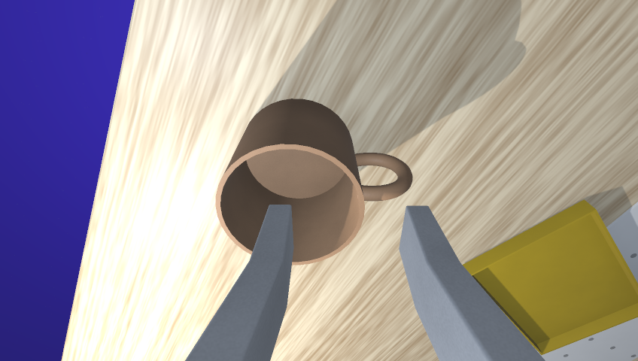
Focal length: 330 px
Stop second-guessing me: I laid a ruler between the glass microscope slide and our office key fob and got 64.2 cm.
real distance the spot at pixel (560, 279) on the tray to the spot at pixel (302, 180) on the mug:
29 cm
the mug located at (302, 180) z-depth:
28.1 cm
